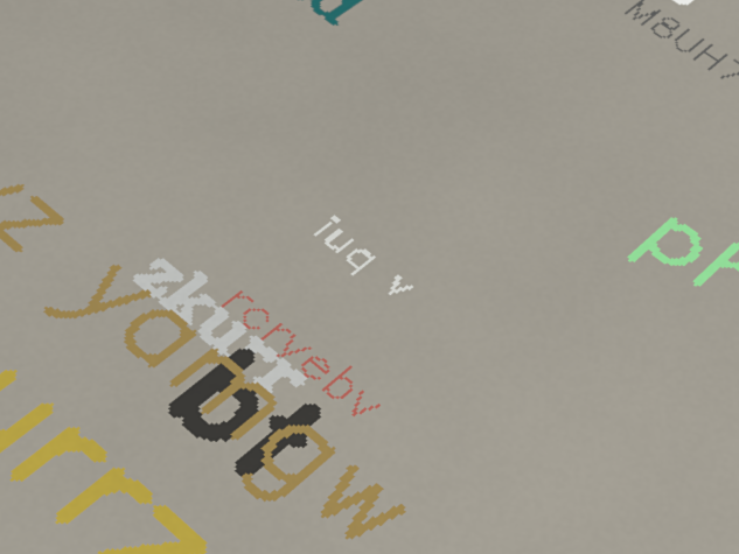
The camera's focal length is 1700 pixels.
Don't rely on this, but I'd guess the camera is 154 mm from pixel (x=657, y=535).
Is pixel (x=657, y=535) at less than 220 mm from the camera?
Yes
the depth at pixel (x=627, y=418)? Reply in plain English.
Seen from the camera, pixel (x=627, y=418) lies at a depth of 179 mm.
